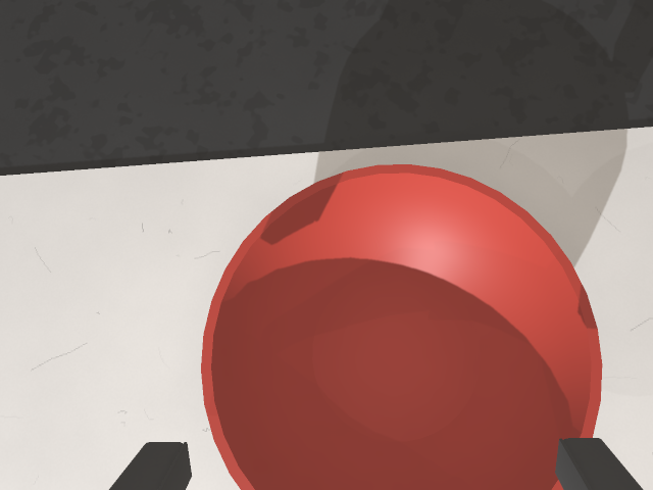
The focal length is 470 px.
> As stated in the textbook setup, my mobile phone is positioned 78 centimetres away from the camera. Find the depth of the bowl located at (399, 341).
Roughly 16.6 centimetres.
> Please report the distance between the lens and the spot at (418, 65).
Roughly 19.9 centimetres.
